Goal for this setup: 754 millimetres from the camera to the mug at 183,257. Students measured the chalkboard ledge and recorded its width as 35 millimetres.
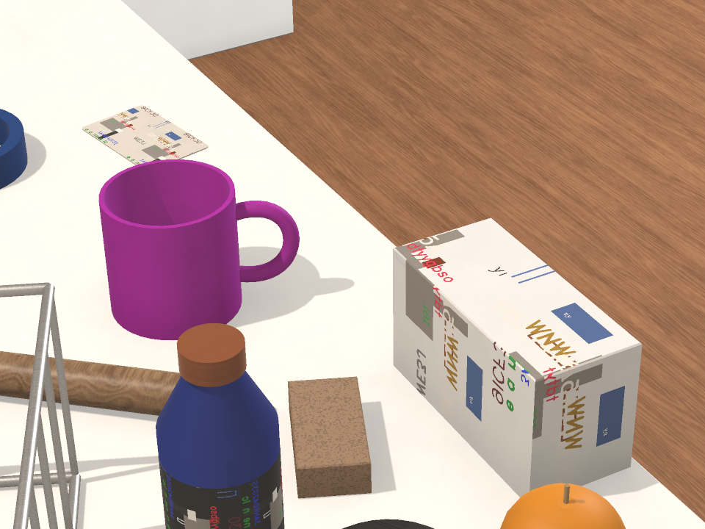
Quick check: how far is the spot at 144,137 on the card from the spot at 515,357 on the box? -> 455 millimetres
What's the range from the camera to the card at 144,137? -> 1199 millimetres
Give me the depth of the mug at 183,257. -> 959 millimetres
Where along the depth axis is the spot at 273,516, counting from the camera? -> 768 millimetres
